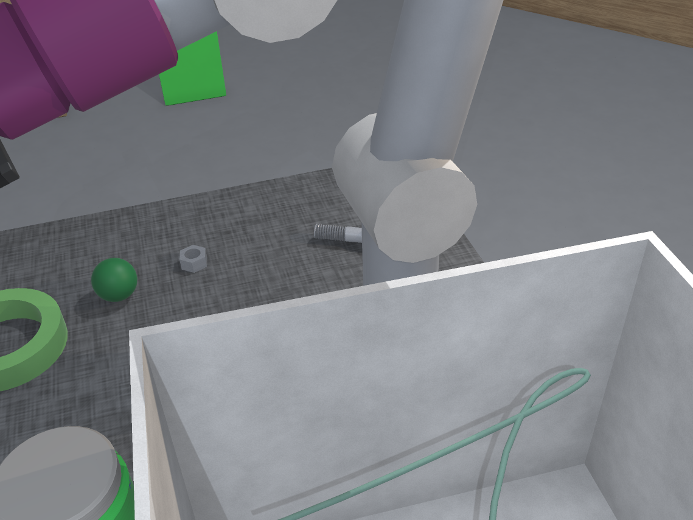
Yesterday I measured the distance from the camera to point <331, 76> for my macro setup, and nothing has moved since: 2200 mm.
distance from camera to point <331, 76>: 2200 mm
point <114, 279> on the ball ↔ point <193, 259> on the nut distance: 74 mm
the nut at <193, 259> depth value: 663 mm
